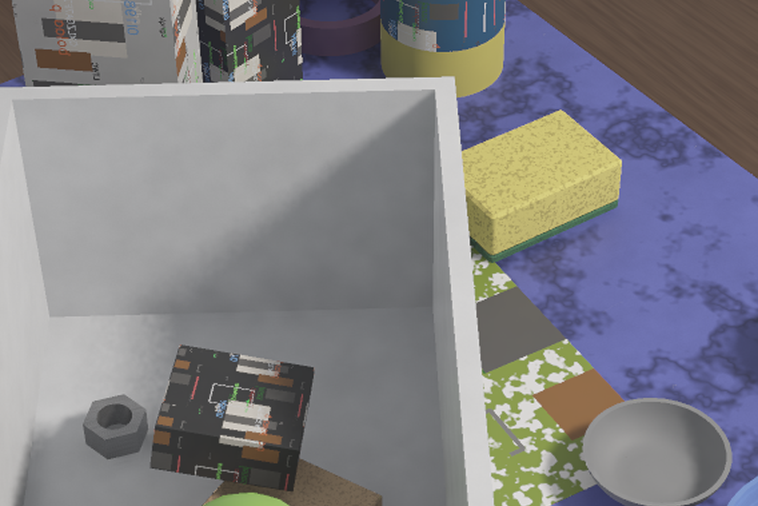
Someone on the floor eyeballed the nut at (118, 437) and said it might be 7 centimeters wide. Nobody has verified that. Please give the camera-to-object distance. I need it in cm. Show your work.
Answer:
True span ≈ 3.5 cm
Opposite edges: (85, 434), (146, 419)
Span in pixels = √((146 − 85)² + (434 − 419)²) = 63 px
Focal length ≈ 1970 px
Distance = focal length × true span / span in pixels = 1970 × 3.5 / 63 = 109.4 cm
